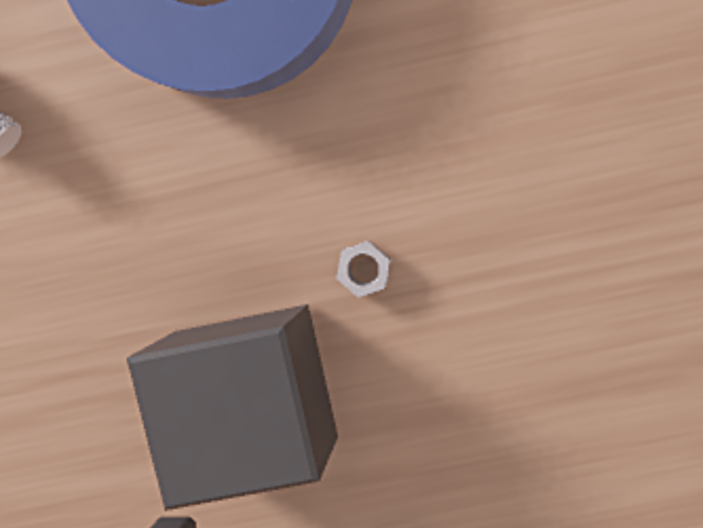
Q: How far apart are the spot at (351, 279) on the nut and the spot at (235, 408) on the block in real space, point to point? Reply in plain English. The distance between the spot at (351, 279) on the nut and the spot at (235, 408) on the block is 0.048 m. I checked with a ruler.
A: I'll go with the given 0.048 m.
